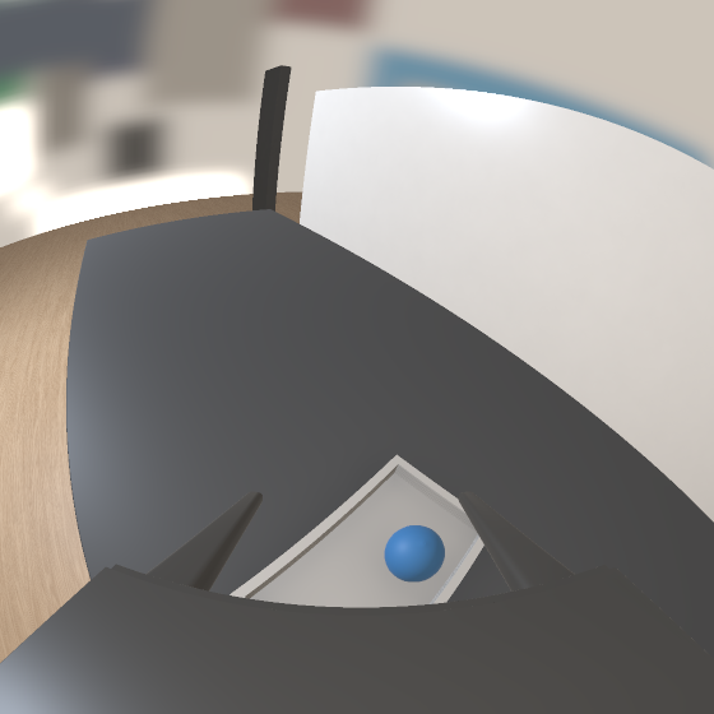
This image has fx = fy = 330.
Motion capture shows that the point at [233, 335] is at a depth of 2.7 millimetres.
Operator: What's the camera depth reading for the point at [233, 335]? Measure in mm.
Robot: About 406 millimetres, going by the photo. Is 2.7 millimetres a typo?
